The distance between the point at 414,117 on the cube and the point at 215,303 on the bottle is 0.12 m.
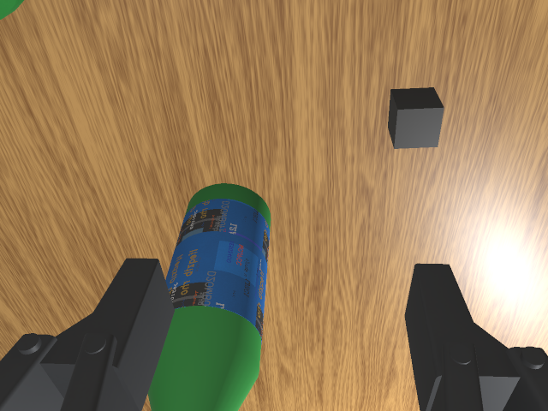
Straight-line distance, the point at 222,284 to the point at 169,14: 0.12 m.
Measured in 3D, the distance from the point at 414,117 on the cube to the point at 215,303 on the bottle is 0.12 m.
